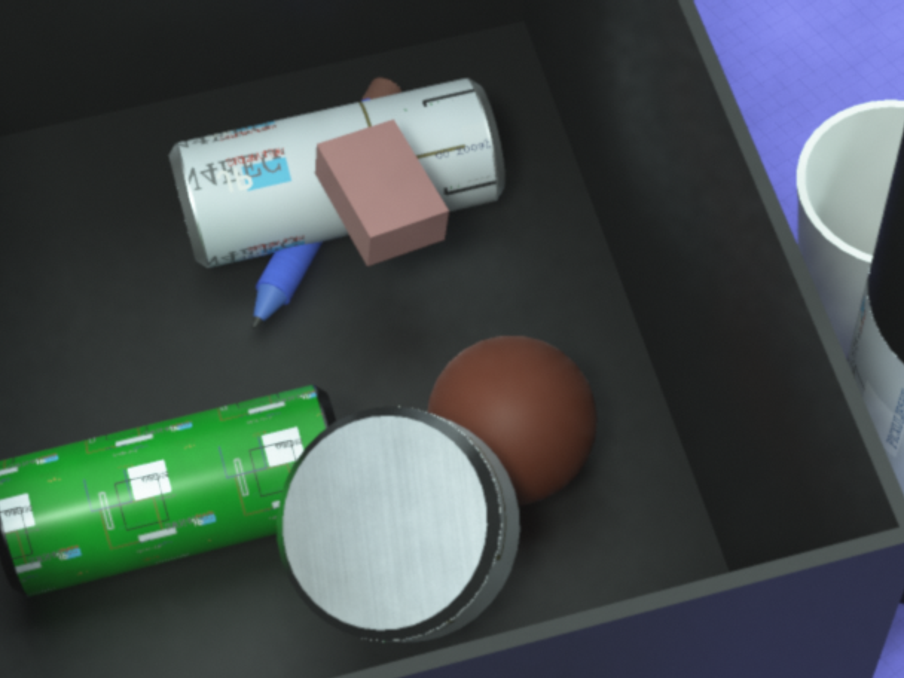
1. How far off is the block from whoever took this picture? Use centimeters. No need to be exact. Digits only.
82
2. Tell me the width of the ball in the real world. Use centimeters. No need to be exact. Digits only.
6
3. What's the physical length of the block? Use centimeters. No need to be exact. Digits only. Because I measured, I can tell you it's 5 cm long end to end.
5
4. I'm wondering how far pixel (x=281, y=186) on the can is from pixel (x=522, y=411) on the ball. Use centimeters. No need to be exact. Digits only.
14
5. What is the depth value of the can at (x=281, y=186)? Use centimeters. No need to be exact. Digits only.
80
